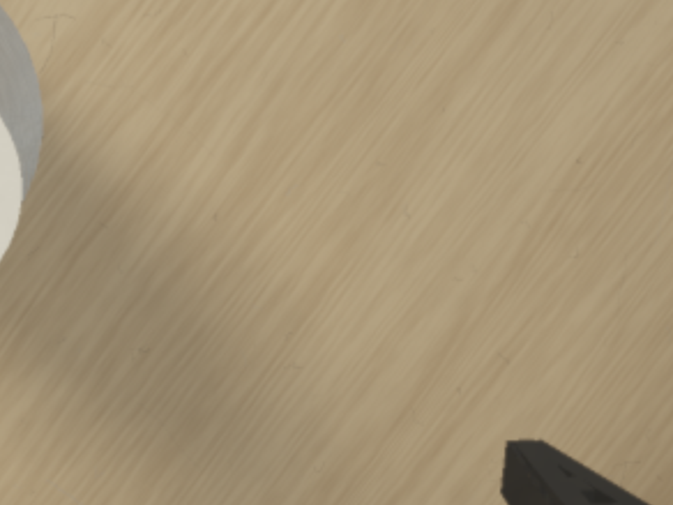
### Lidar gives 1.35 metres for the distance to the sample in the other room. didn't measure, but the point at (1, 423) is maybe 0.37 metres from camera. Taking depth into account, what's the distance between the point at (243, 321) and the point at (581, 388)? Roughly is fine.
0.12 metres.

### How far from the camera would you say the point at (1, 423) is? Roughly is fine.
0.31 metres.

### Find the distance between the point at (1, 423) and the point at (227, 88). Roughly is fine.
0.11 metres.

